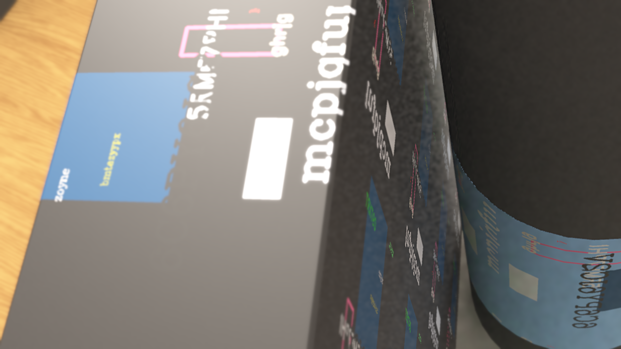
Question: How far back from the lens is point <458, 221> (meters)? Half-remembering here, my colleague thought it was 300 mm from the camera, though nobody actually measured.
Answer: 0.409

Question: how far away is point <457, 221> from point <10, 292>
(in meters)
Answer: 1.073

